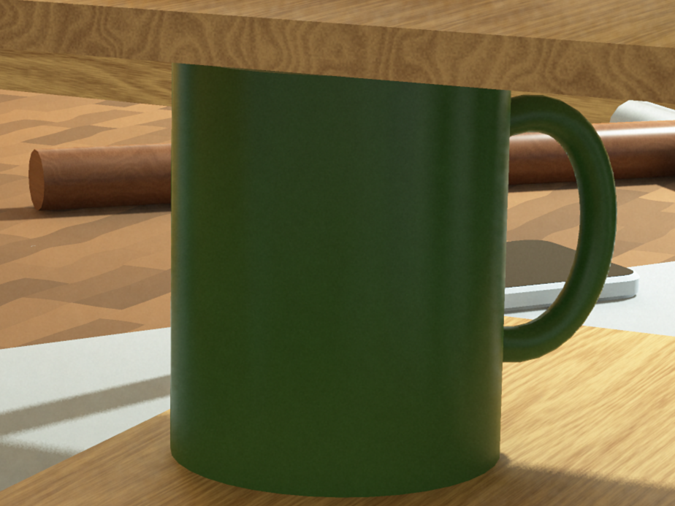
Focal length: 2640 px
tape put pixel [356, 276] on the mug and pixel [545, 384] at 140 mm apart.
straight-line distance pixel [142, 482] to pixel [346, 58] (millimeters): 182
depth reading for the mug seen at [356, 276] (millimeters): 646
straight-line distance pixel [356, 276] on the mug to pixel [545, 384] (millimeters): 140
